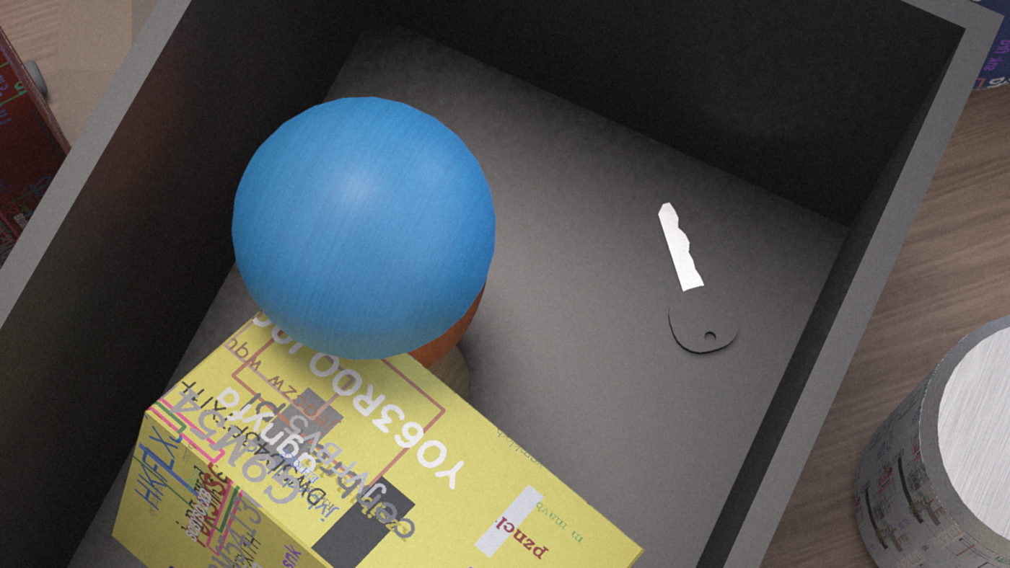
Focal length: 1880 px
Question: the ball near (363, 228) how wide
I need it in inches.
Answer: roughly 2.6 inches

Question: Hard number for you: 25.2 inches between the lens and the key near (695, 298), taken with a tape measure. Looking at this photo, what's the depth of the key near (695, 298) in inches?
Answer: 25.2 inches

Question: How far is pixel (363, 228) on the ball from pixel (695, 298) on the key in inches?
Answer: roughly 8.2 inches

